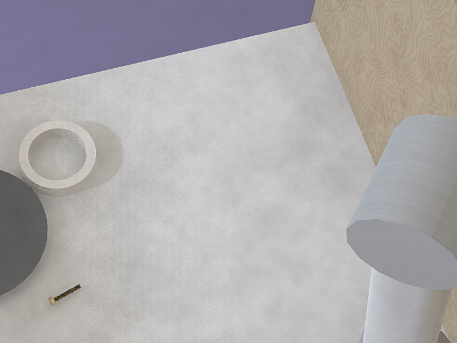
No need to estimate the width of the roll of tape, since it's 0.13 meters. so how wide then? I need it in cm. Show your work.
Real size = 13.0 cm (your figure)
No estimate is needed, so the answer is 13.0 cm.
